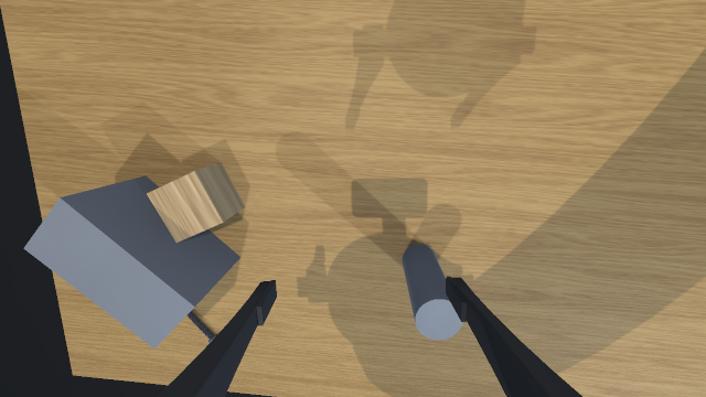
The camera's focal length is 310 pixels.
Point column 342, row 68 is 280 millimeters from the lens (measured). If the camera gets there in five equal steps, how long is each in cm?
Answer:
5.6 centimetres.
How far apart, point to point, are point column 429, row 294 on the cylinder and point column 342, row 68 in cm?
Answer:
~20.5 centimetres.
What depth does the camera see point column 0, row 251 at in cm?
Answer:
~140.2 centimetres.
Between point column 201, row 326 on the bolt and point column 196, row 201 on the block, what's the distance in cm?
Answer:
~16.9 centimetres.
